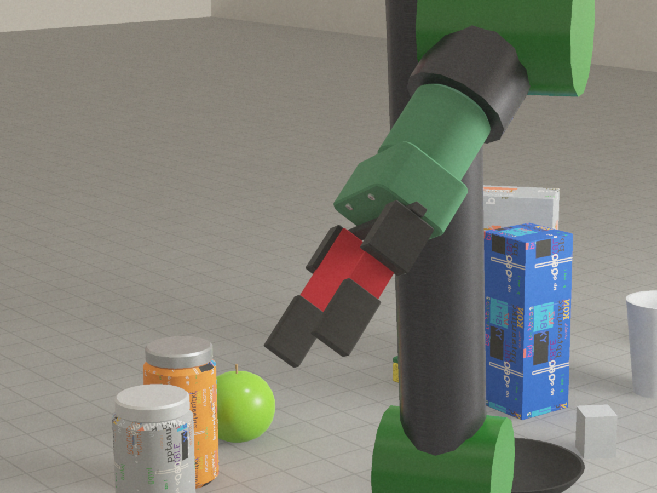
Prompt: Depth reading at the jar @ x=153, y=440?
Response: 135 cm.

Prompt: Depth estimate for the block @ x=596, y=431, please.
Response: 158 cm.

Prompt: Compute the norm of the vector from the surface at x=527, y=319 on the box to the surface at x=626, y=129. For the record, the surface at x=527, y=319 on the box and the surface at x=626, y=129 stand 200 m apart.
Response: 200 m can't be right. It looks like about 199 cm.

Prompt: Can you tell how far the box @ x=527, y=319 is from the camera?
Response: 167 cm.

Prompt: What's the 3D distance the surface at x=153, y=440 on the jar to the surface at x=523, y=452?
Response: 40 cm.

